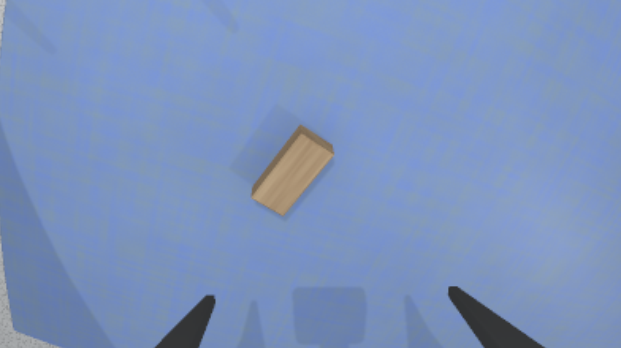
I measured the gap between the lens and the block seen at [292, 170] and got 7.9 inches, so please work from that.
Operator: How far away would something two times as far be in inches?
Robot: That would be 15.8 inches.
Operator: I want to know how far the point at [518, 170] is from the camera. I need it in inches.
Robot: It's 8.7 inches away.
